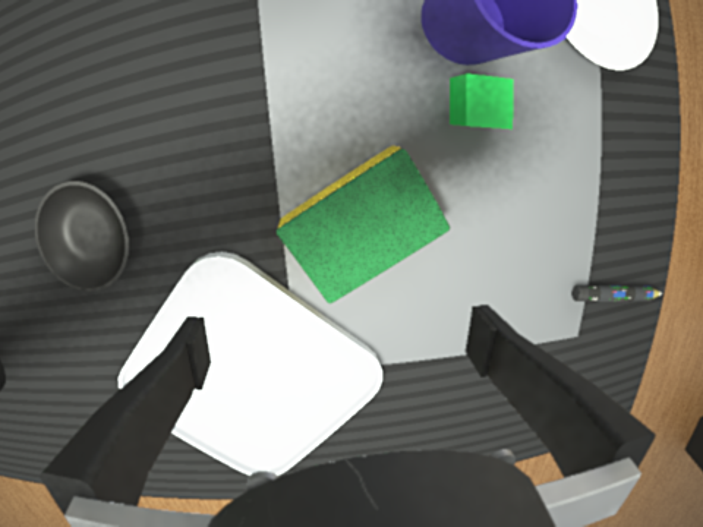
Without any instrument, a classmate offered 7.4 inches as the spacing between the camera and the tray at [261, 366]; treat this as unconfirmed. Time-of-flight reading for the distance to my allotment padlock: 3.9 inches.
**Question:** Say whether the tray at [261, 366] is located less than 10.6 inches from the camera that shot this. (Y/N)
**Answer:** N.

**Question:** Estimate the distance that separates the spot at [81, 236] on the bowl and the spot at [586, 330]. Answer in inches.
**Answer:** About 20.6 inches.

